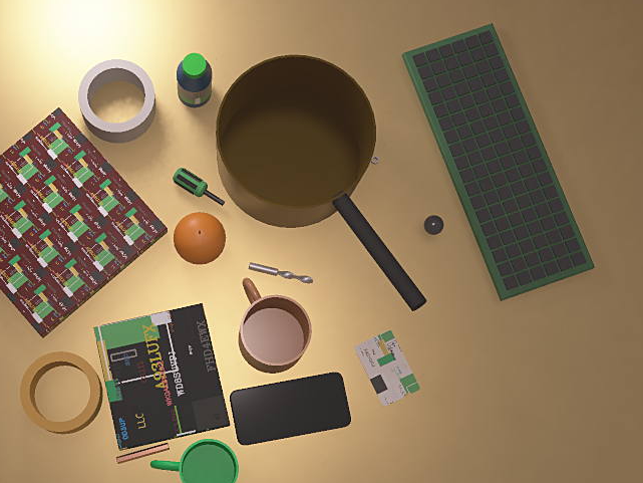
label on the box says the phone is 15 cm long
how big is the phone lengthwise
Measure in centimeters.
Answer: 15 cm.
